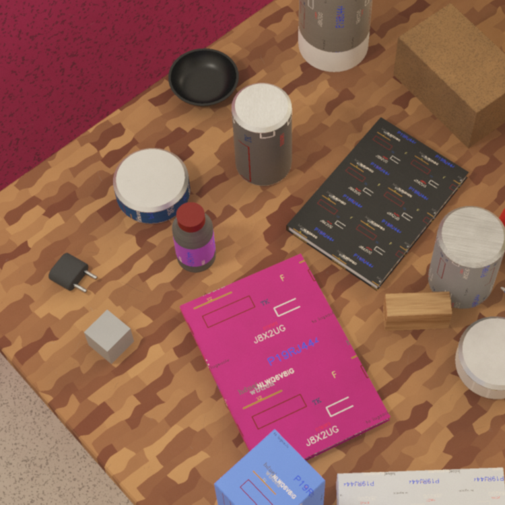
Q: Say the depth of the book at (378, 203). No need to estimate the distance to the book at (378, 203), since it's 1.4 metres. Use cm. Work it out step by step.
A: Depth = 140.0 cm (as stated)
So the depth is 140.0 cm.
